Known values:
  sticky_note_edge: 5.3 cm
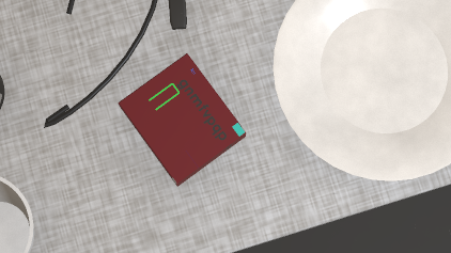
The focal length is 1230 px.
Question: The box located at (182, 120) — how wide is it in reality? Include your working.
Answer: Depth ~ 105.9 cm
Opposite edges: (148, 144), (216, 94)
Apparent size = sqrt((216 - 148)**2 + (144 - 94)**2) = 84 px
Real size = depth * apparent size / focal length = 105.9 * 84 / 1230 = 7.2 cm
